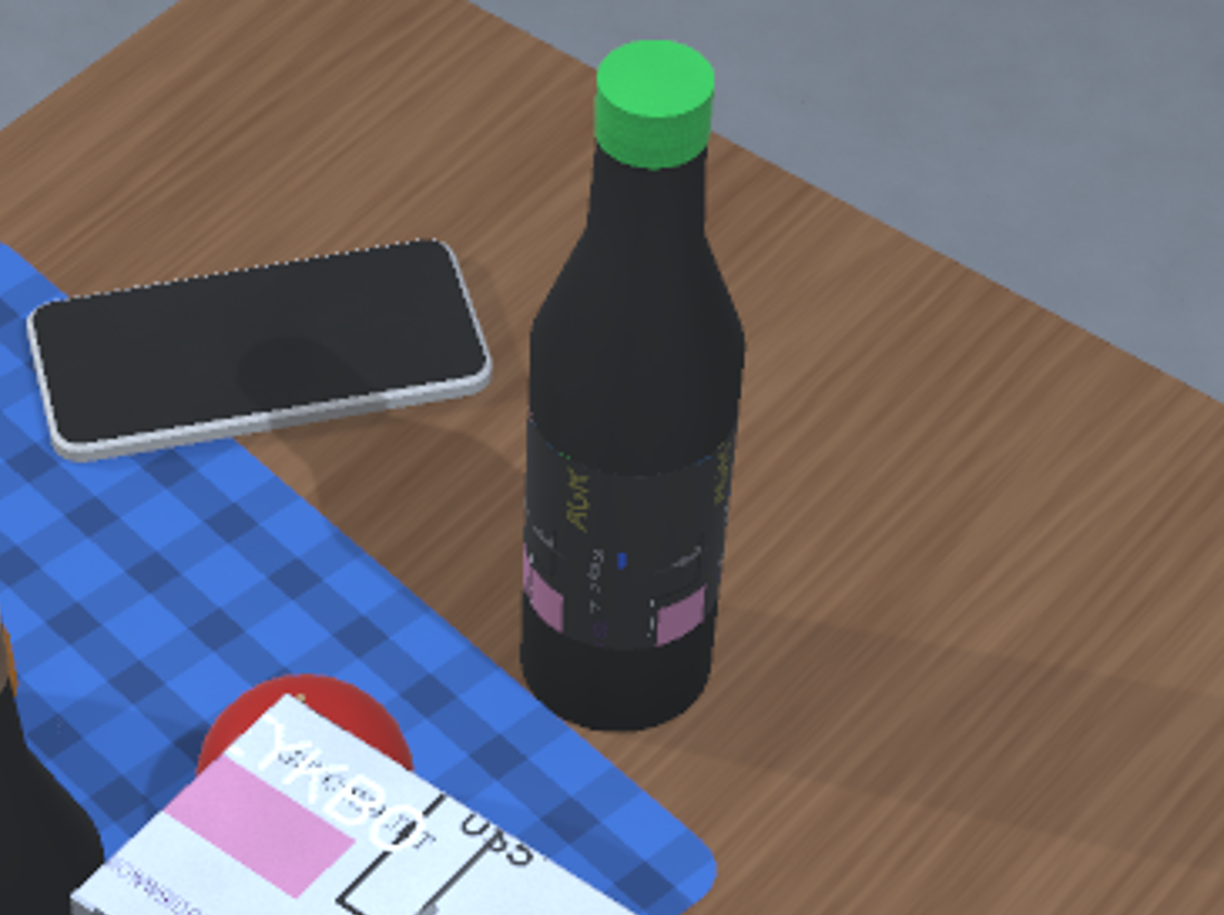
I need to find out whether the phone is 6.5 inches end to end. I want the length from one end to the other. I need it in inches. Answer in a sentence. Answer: The overall length of the phone works out to 5.8 inches.
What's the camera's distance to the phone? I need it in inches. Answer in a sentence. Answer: Relative to the camera, the phone sits at a depth of 41.4 inches.
